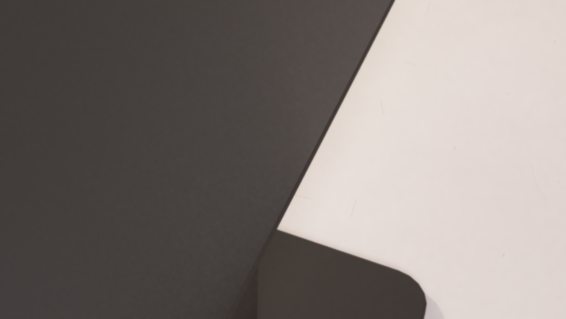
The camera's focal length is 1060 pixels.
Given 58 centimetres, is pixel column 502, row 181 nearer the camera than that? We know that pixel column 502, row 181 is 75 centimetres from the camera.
Nope.
